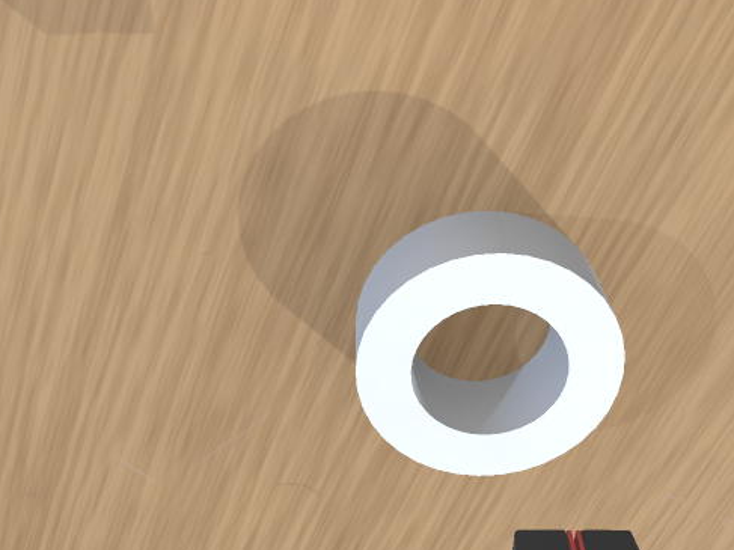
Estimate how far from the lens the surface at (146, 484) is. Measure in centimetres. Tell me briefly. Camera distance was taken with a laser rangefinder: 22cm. From what you told me, 22cm.
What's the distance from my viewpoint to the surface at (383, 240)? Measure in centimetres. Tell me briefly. It's 18.8cm away.
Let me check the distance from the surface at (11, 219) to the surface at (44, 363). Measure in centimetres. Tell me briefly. It comes to 3.6cm.
